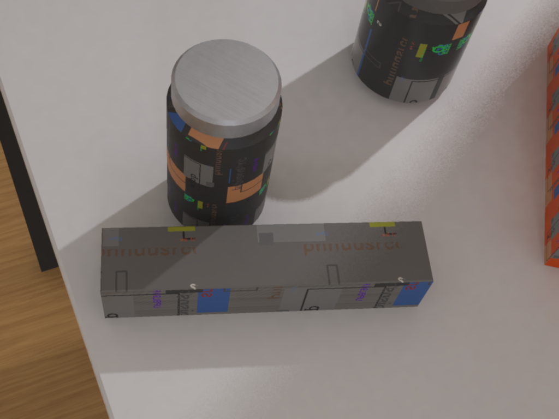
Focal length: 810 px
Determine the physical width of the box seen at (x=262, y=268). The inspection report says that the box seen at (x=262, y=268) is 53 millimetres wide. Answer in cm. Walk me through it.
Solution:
True size = 5.3 cm (your figure)
No estimate is needed, so the answer is 5.3 cm.
